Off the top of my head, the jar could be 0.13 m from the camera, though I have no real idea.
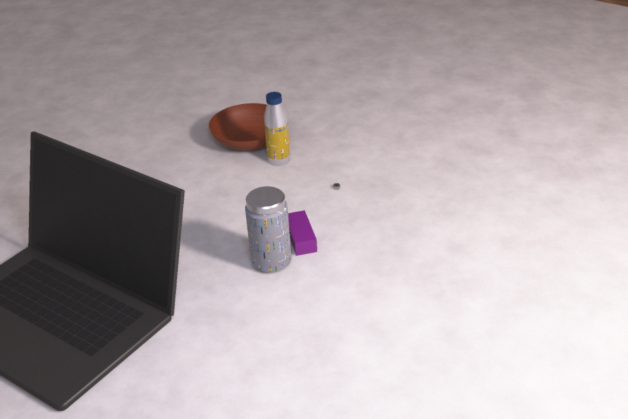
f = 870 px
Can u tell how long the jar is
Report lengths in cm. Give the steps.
Depth ≈ 143.1 cm
Endpoints: (264, 186), (271, 272)
Size in the image = sqrt((271 - 264)^2 + (272 - 186)^2) = 86 px
Actual size = depth * size in the image / focal length = 143.1 * 86 / 870 = 14.1 cm
